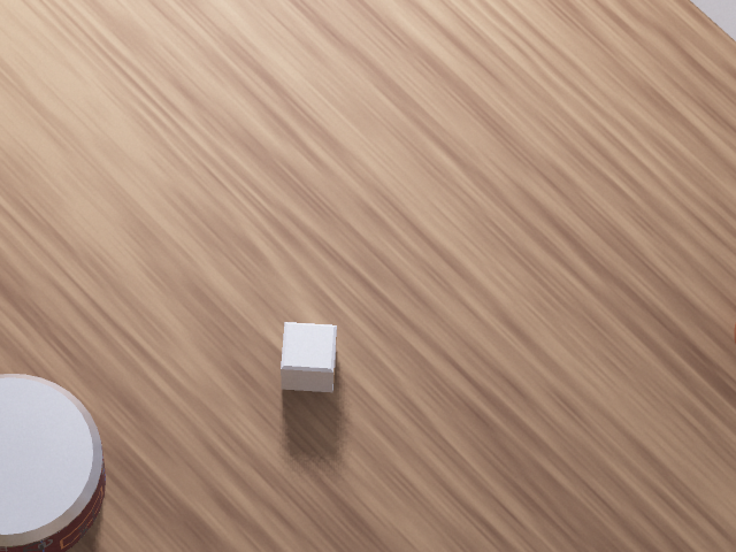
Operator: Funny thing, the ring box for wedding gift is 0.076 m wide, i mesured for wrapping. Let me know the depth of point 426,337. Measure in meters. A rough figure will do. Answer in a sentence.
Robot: Its depth is about 1.5 m.
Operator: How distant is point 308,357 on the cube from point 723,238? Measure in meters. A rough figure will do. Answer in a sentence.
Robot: The distance is about 0.2 m.
